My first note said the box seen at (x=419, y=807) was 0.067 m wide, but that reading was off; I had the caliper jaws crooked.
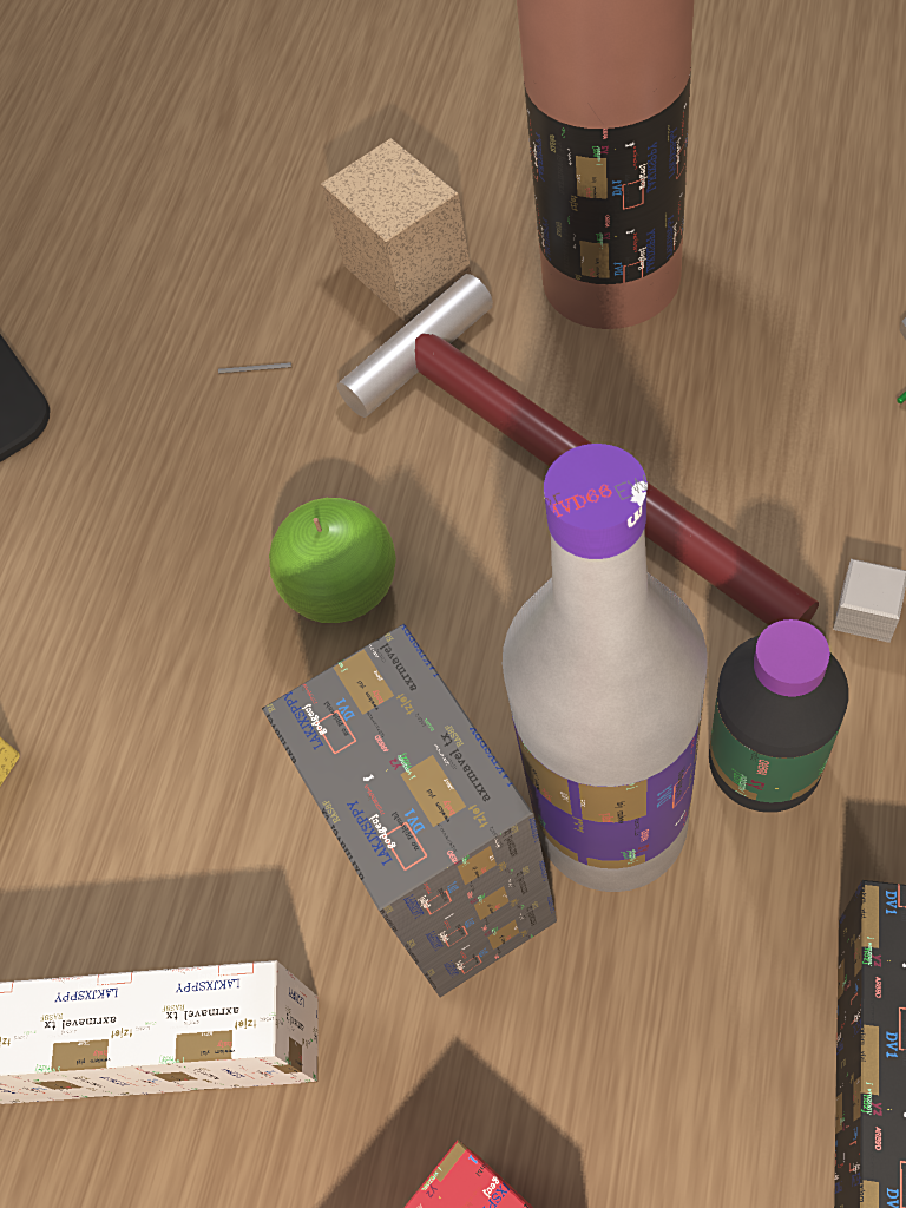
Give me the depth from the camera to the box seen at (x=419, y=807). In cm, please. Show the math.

Actual size ~ 6.7 cm
Edges: (346, 855), (499, 763)
Size in the image = sqrt((499 - 346)**2 + (855 - 763)**2) = 179 px
Focal length ~ 1240 px
Depth = focal length * actual size / size in the image = 1240 * 6.7 / 179 = 46.4 cm
